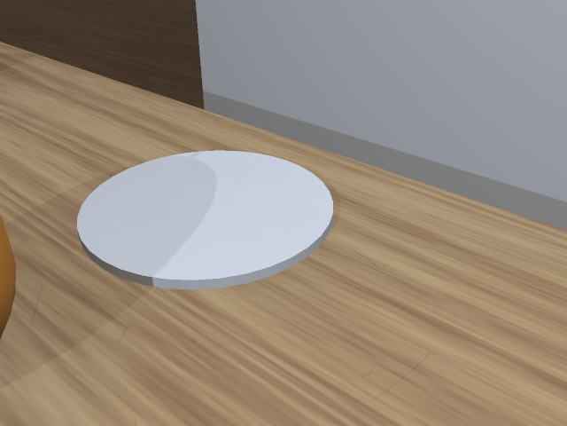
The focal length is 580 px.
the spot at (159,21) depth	371.6 centimetres.
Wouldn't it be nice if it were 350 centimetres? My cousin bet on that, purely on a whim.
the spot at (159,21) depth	371.6 centimetres.
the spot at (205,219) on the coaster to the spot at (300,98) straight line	52.8 centimetres.
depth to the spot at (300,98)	73 centimetres.
